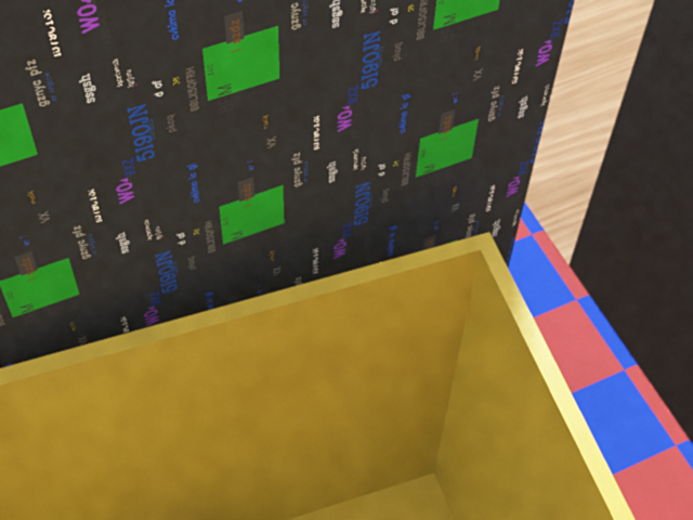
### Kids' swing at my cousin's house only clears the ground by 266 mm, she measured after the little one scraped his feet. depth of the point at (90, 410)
367 mm.

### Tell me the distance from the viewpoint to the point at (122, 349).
346 mm.

